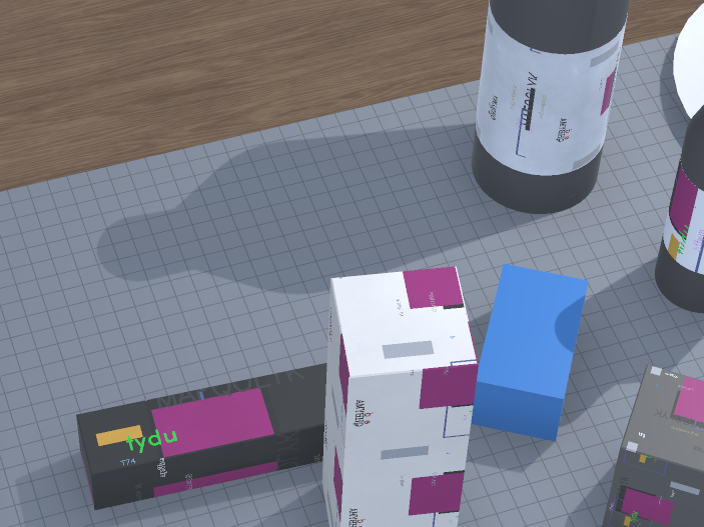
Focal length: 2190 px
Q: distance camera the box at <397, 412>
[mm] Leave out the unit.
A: 1172
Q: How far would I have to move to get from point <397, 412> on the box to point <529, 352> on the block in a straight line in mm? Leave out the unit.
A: 199
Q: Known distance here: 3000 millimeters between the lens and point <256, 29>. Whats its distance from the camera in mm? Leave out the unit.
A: 3000
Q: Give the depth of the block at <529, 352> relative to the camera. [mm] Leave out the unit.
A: 1469
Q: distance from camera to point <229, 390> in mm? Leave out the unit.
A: 1448
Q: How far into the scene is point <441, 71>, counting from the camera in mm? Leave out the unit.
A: 2962
